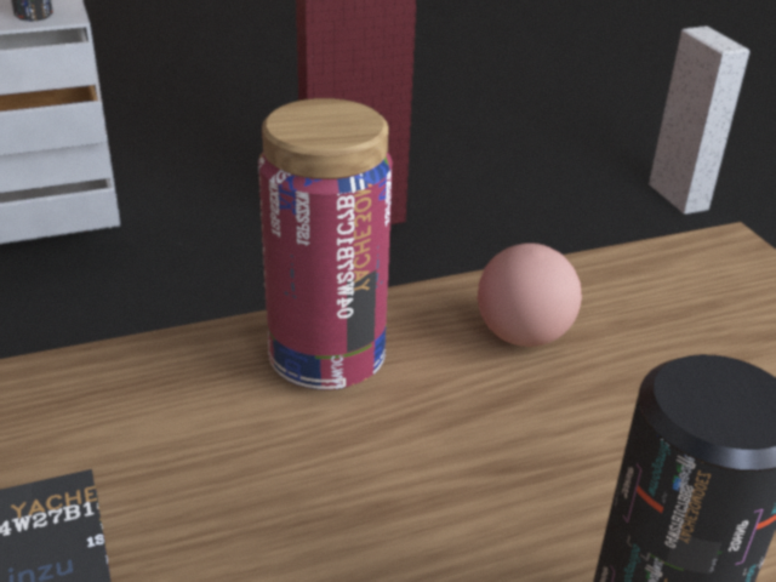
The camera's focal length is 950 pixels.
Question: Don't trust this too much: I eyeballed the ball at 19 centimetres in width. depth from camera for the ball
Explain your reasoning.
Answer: Real size ≈ 5.4 cm
Endpoints: (478, 295), (580, 295)
Apparent size = 580 - 478 = 102 px
Depth = focal length * real size / apparent size = 950 * 5.4 / 102 = 50.3 cm
